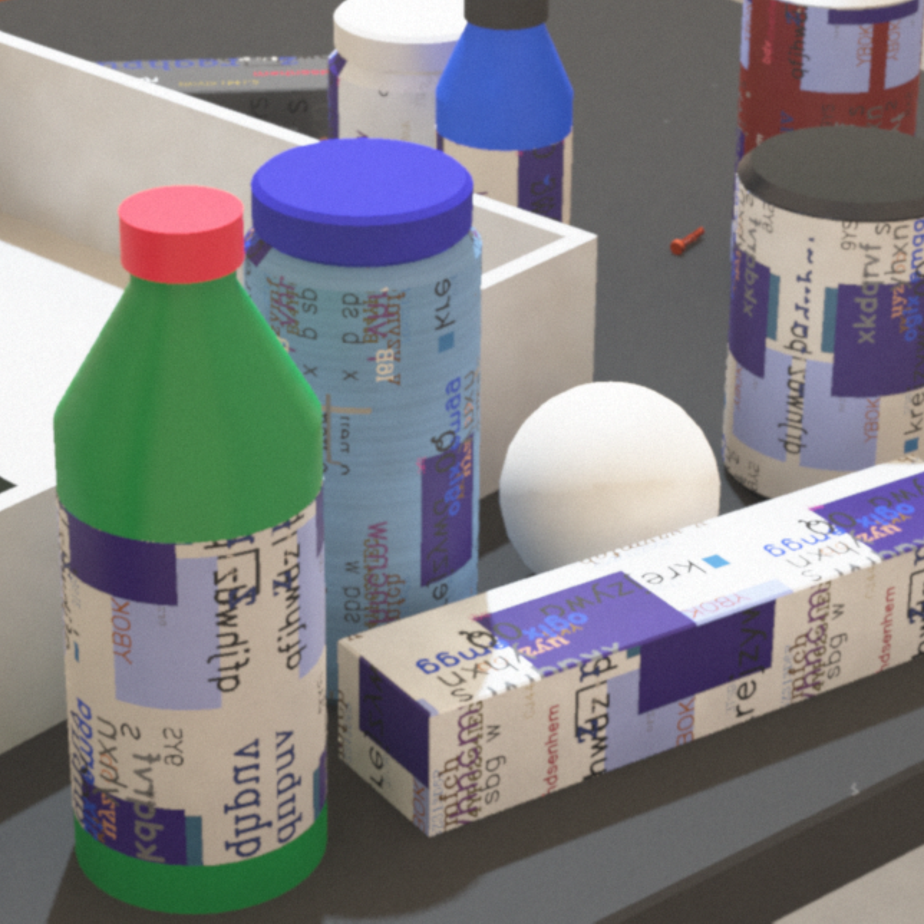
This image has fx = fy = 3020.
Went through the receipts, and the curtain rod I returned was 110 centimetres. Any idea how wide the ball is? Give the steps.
Depth ≈ 90.0 cm
Endpoints: (500, 500), (702, 435)
Apparent size = √((702 - 500)² + (500 - 435)²) = 212 px
True size = depth × apparent size / focal length = 90.0 × 212 / 3020 = 6.3 cm
